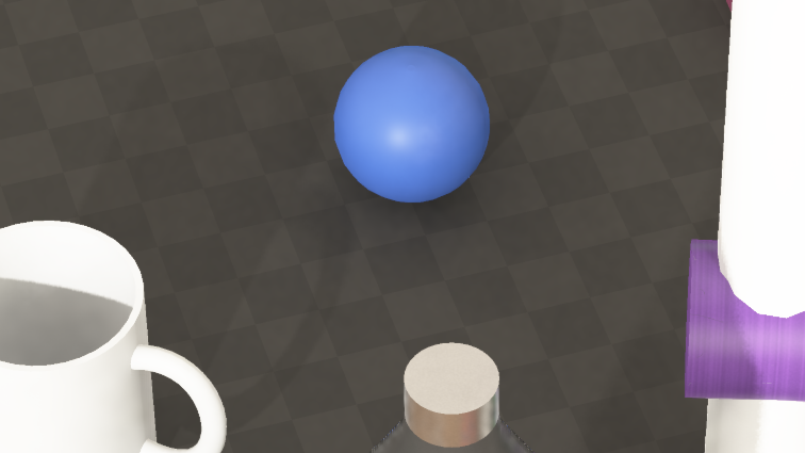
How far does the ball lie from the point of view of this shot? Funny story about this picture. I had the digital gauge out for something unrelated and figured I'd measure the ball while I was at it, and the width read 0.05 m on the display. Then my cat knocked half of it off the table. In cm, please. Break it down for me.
Actual size: about 5.0 cm, as given
Edge pixels: (334, 124), (489, 124)
Size in the image = 489 - 334 = 155 px
Focal length: about 4130 px
Distance = focal length * actual size / size in the image = 4130 * 5.0 / 155 = 133.2 cm
